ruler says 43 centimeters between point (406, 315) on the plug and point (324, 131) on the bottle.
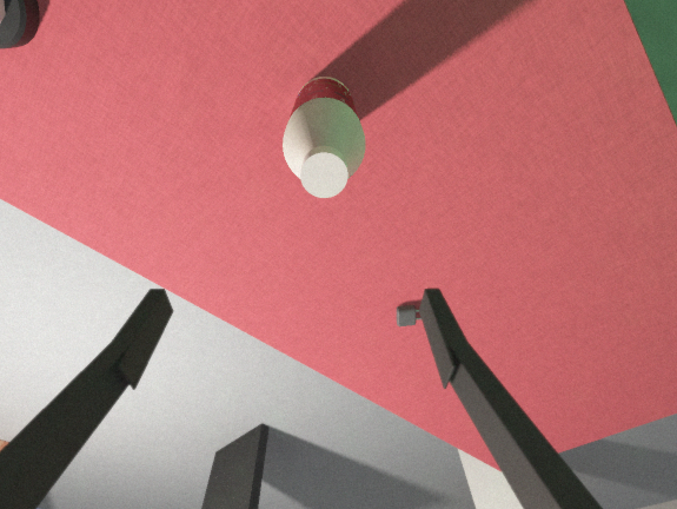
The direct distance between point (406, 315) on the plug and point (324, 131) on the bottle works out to 43 centimeters.
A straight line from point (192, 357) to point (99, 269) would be 76.4 centimeters long.
